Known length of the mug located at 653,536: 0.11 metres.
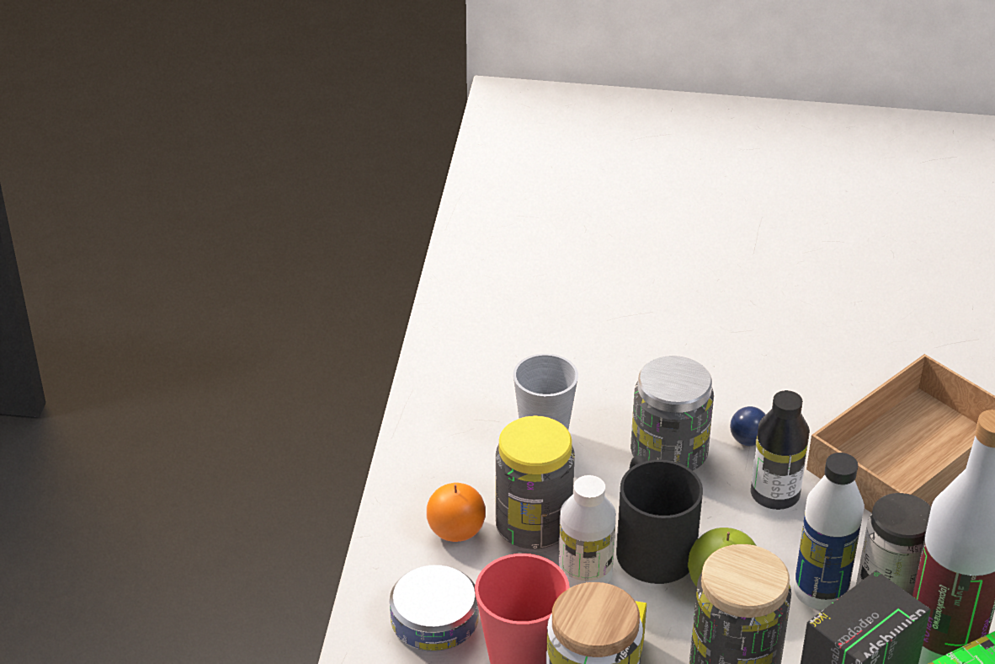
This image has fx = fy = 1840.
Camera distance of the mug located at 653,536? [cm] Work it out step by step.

Real span = 11.0 cm, as given
Endpoints: (652, 582), (664, 460)
Apparent span = sqrt((664 - 652)**2 + (582 - 460)**2) = 123 px
Distance = focal length * real span / apparent span = 1840 * 11.0 / 123 = 164.6 cm
